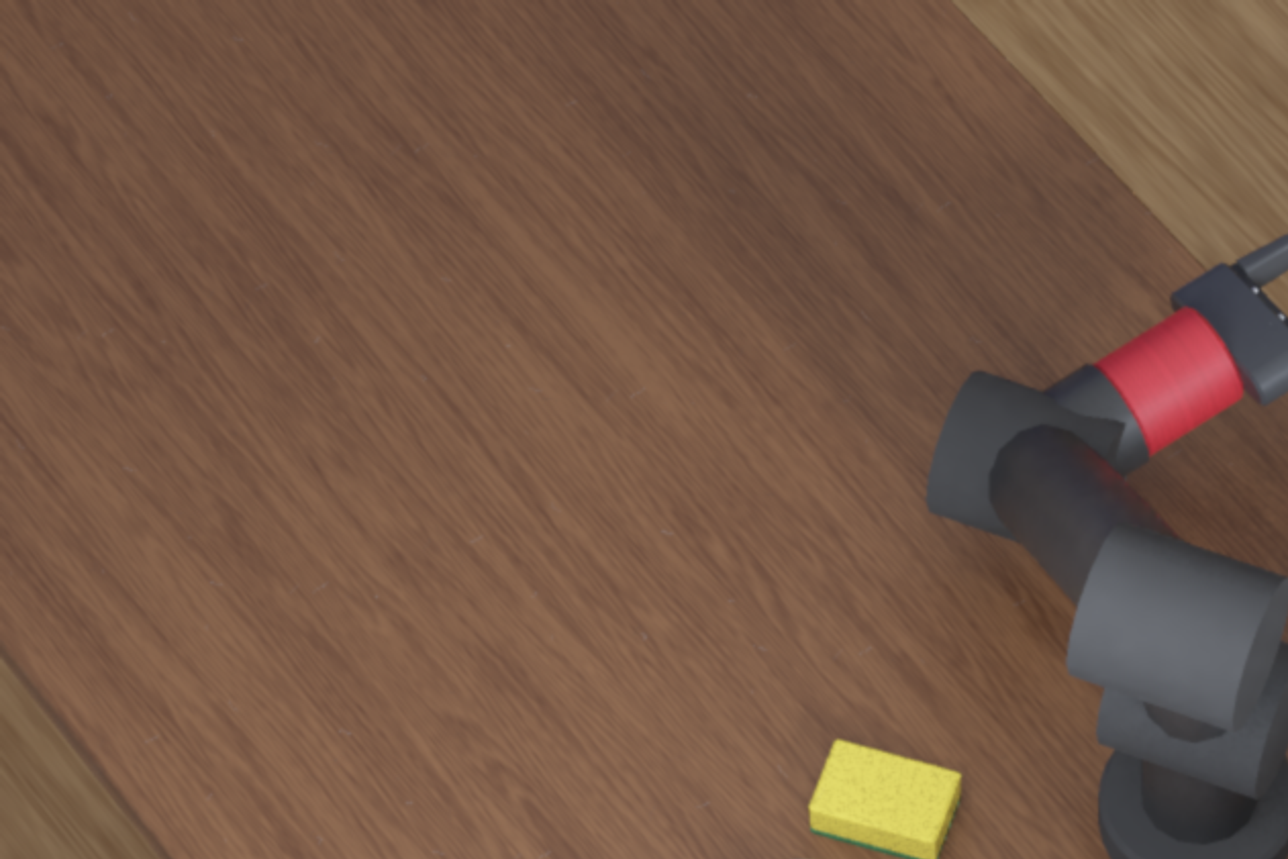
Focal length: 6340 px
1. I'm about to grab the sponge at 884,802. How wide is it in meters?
0.06 m.
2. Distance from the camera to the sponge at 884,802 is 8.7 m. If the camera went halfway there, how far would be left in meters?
4.35 m.
